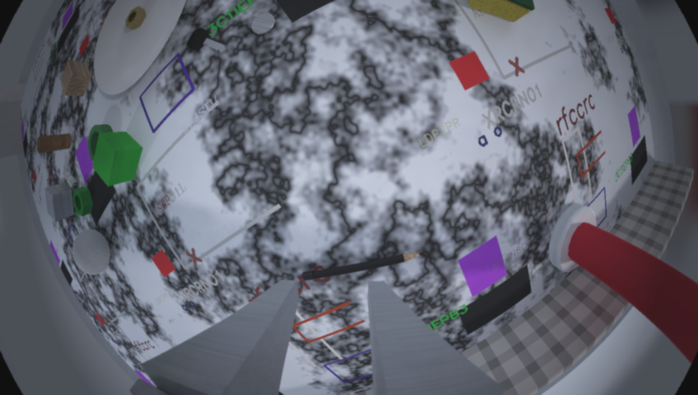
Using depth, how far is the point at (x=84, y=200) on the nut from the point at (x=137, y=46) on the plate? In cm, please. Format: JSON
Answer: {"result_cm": 23.1}
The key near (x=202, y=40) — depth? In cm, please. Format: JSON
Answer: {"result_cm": 16.5}
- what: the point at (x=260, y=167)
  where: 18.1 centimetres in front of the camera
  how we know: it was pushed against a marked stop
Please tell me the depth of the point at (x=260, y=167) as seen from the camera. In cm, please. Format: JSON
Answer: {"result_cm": 18.1}
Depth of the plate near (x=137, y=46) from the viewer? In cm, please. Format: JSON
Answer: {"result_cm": 14.5}
